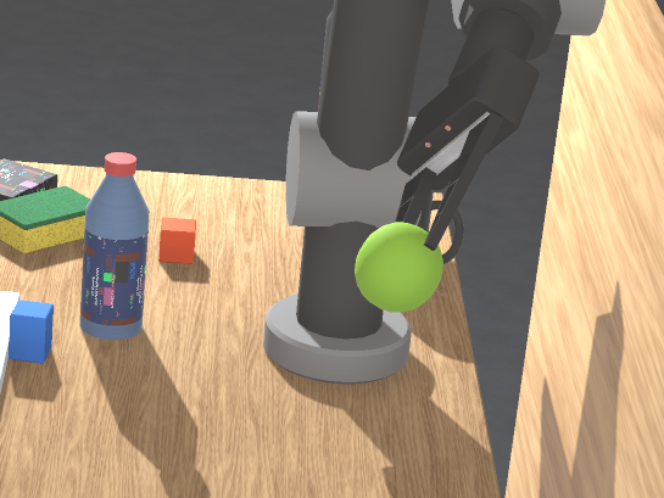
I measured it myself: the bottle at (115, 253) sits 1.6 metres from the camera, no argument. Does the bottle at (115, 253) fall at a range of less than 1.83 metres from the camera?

Yes.

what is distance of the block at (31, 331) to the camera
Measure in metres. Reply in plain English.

Depth: 1.57 metres.

